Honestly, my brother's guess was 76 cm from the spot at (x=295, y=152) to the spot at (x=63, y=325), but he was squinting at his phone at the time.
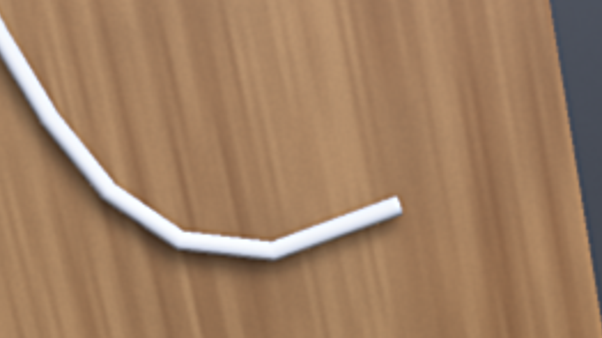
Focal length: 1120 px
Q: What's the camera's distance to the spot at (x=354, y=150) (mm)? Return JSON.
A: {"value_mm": 227}
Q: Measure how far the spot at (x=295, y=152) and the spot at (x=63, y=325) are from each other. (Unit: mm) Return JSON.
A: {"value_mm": 60}
